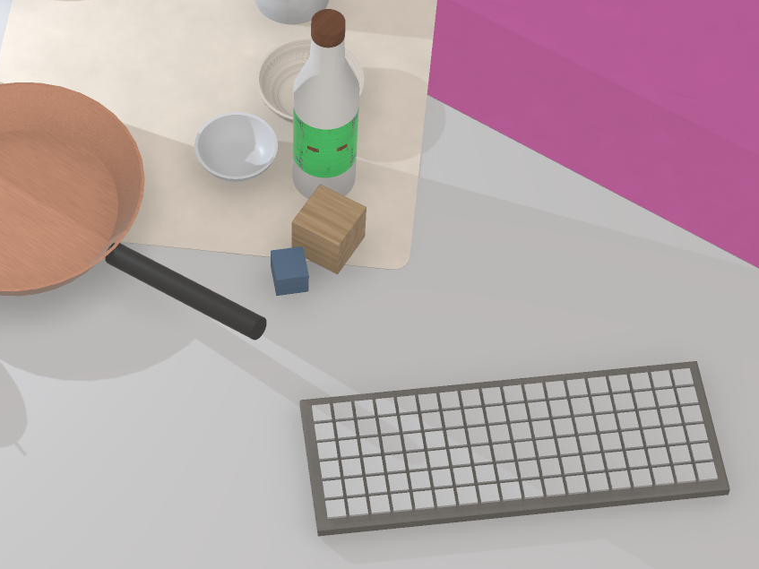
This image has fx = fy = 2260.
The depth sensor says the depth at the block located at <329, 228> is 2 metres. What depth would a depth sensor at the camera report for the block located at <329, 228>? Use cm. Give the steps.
Depth ≈ 200.0 cm (from the question)
There's nothing to calculate: the depth is 200.0 cm.
